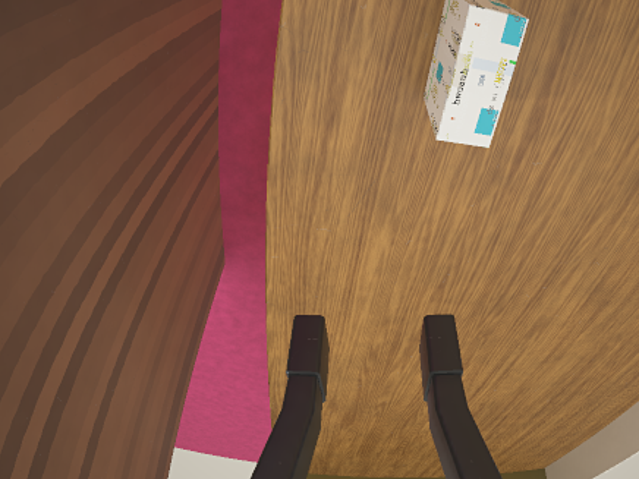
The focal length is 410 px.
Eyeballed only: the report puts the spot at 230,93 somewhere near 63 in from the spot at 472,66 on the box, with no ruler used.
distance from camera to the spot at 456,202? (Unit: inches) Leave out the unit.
17.2

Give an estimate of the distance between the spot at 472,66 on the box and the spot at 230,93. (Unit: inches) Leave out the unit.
46.9

